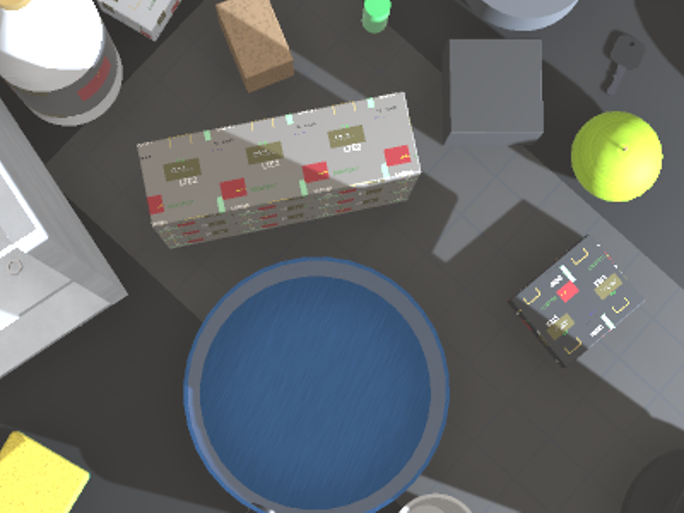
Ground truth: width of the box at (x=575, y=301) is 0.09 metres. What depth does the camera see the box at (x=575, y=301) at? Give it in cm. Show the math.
Physical size ≈ 9.0 cm (given)
Edge pixels: (536, 334), (616, 267)
Apparent size = √((616 - 536)² + (334 - 267)²) = 104 px
Focal length ≈ 1750 px
Distance from the camera = focal length × physical size / apparent size = 1750 × 9.0 / 104 = 151.4 cm
